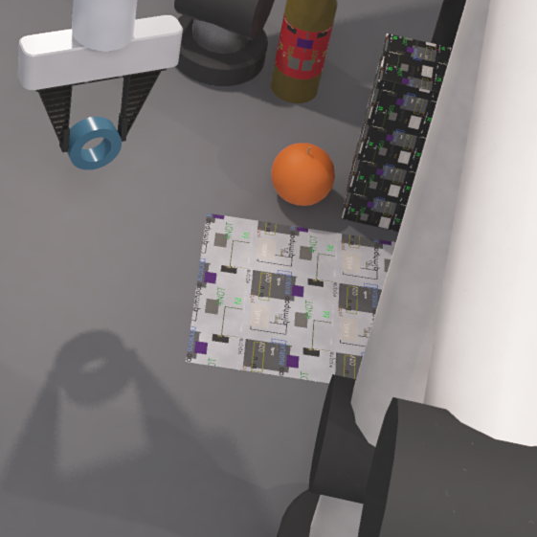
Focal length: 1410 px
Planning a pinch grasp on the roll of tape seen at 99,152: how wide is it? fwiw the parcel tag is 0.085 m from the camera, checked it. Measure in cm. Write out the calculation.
Distance from the camera ≈ 139.4 cm
Edge pixels: (68, 155), (116, 131)
Span in the image = sqrt((116 - 68)^2 + (155 - 131)^2) = 54 px
Real span = distance from the camera * span in the image / focal length = 139.4 * 54 / 1410 = 5.3 cm
